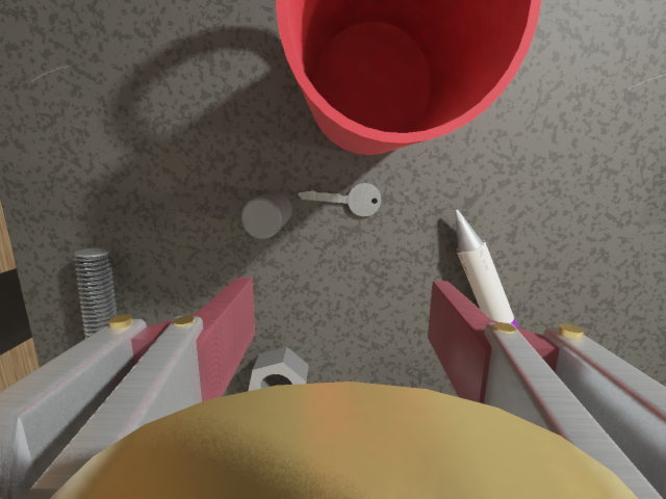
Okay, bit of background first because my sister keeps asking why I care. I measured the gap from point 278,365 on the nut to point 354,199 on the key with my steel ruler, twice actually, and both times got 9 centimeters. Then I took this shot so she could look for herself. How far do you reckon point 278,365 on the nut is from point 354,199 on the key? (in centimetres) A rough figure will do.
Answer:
9 centimeters
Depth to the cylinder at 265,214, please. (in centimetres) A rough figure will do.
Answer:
13 centimeters
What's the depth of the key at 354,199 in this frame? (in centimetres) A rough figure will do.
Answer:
15 centimeters
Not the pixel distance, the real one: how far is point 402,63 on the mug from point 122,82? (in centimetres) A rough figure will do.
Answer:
12 centimeters
